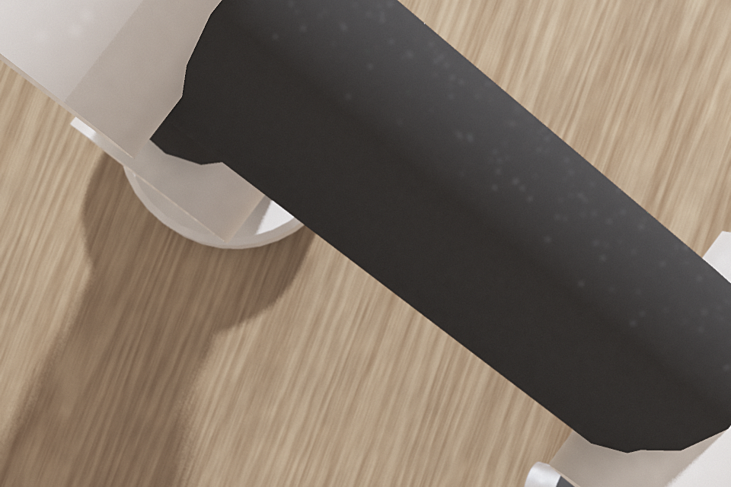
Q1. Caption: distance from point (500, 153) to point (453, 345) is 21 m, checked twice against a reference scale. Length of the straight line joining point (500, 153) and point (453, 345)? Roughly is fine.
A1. It looks closer to 0.47 m, so I'd double-check that 21 m.

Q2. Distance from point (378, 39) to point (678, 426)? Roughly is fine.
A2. ~0.16 m

